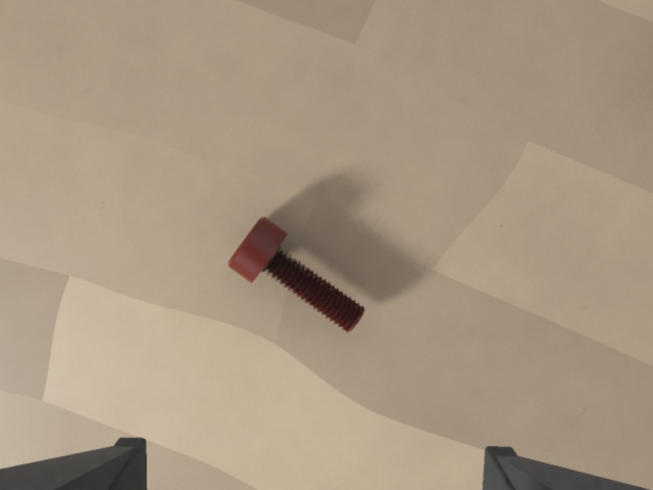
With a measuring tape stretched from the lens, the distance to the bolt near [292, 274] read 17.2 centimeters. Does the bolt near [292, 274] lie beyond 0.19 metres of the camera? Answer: No.
